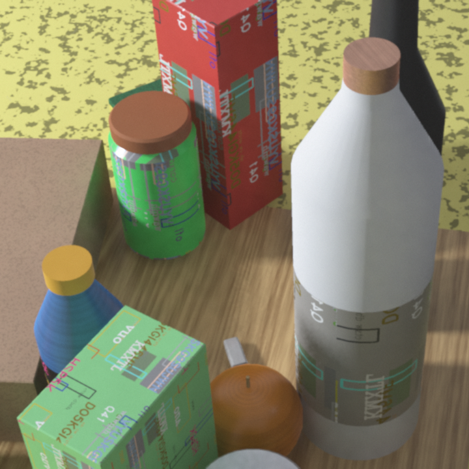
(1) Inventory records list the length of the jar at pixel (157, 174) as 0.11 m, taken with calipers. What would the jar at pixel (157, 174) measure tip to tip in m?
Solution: 0.11 m
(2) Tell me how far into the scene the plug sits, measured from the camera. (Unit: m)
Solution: 0.667 m
